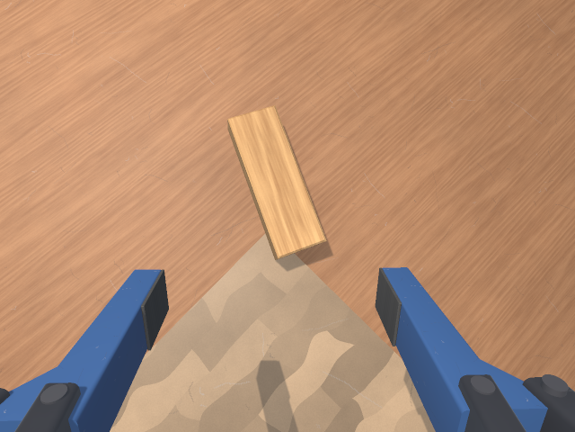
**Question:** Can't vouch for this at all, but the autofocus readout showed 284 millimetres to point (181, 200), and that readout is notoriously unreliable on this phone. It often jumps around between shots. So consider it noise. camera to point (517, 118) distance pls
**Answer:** 301 millimetres

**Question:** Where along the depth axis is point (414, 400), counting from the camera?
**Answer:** 250 millimetres

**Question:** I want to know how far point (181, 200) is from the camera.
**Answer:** 253 millimetres

